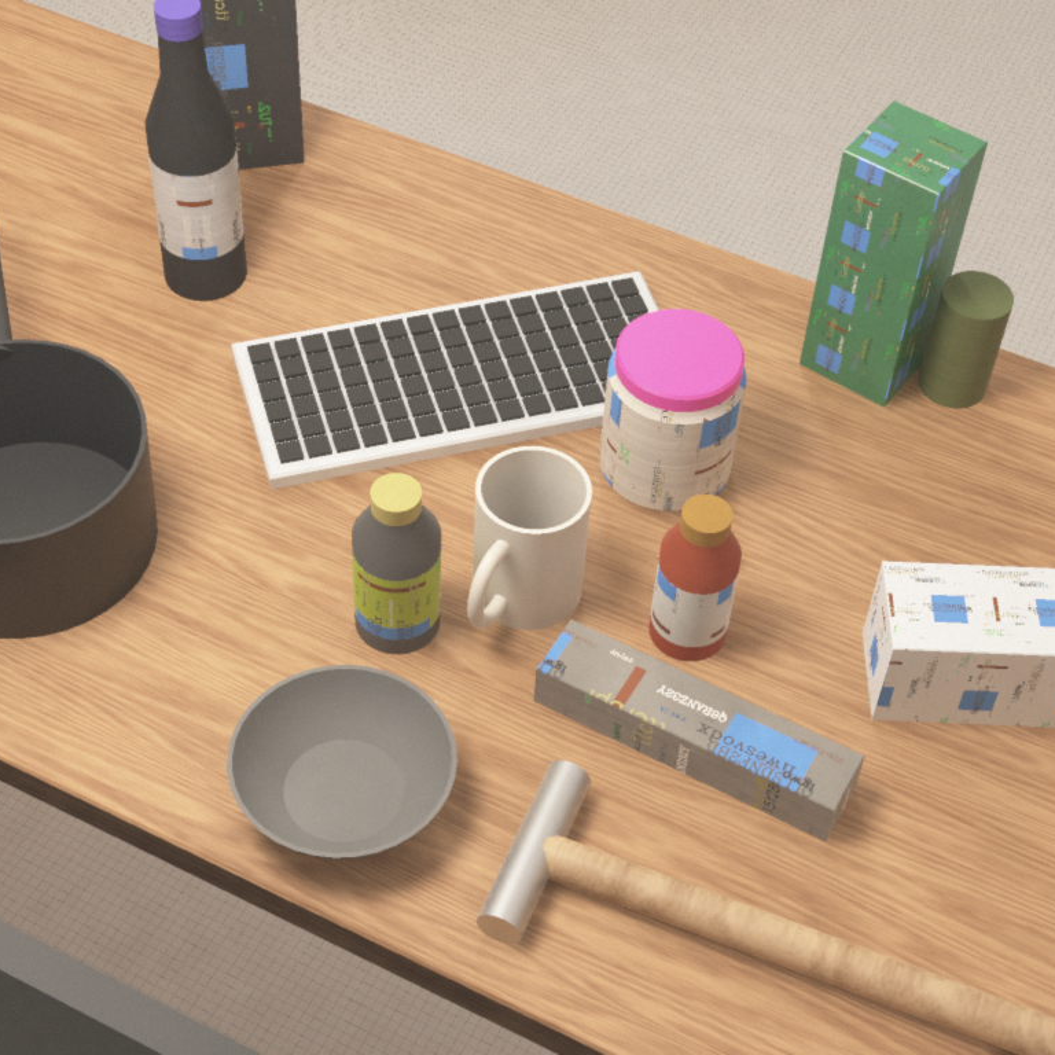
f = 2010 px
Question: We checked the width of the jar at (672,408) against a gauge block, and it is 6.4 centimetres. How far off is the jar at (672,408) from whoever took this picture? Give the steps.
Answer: Real size = 6.4 cm, as given
Edges: (604, 398), (740, 421)
Apparent size = sqrt((740 - 604)**2 + (421 - 398)**2) = 138 px
Depth = focal length * real size / apparent size = 2010 * 6.4 / 138 = 93.2 cm
